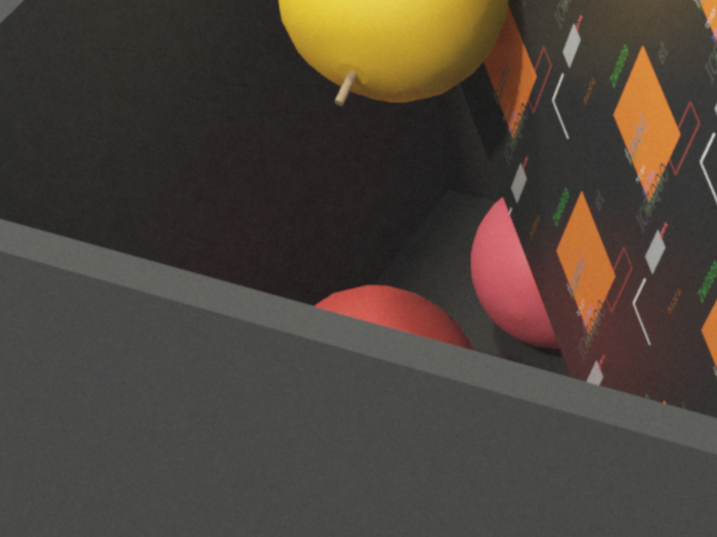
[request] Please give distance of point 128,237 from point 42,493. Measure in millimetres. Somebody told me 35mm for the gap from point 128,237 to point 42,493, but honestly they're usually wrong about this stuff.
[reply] around 121mm
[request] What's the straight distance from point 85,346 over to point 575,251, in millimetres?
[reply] around 167mm
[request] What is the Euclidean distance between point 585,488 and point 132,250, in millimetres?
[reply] around 249mm
